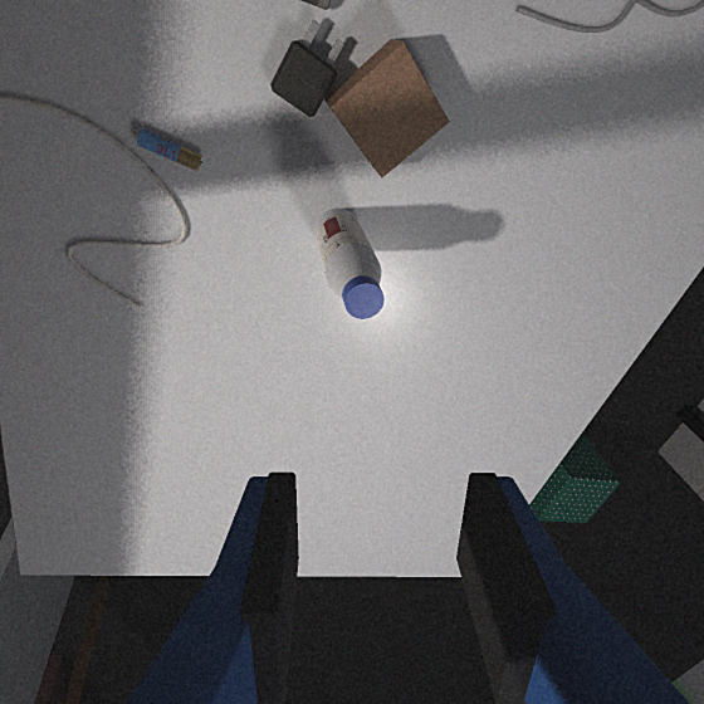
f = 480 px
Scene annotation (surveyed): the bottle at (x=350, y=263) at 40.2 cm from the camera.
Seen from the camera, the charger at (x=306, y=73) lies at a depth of 40.4 cm.
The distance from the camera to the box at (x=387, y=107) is 40.9 cm.
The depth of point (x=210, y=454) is 67.1 cm.
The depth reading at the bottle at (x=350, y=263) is 40.2 cm.
